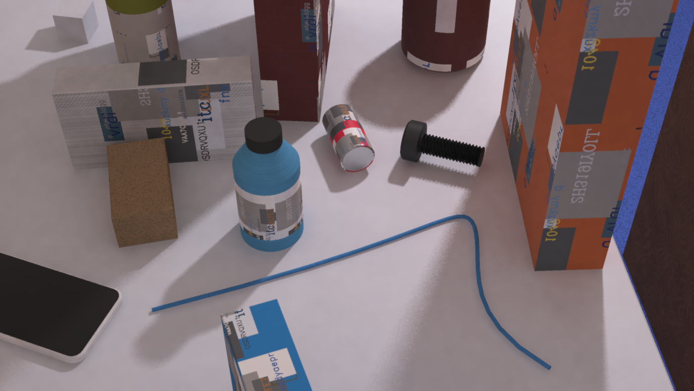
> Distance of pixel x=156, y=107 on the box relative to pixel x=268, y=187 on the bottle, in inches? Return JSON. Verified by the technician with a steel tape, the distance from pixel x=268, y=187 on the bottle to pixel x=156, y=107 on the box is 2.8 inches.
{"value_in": 2.8}
